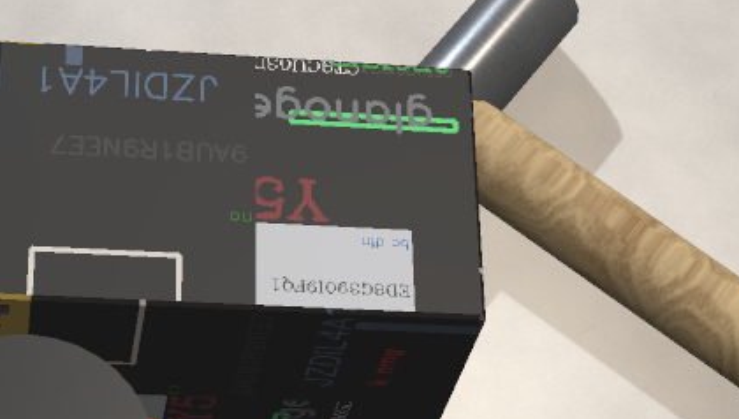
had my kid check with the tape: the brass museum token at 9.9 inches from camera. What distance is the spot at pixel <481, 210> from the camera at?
25.4 inches
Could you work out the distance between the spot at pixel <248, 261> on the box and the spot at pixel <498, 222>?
8 inches
